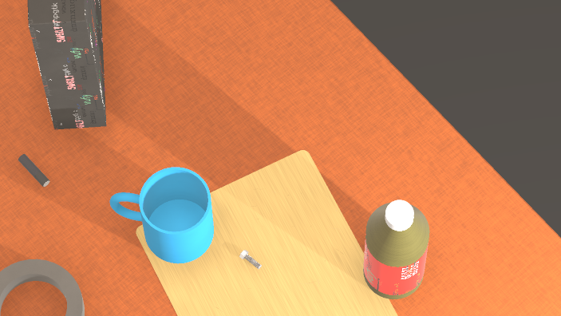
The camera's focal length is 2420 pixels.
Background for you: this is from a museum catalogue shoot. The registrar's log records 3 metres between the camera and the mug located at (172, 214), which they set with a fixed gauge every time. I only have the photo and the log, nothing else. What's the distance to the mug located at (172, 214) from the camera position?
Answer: 3 metres
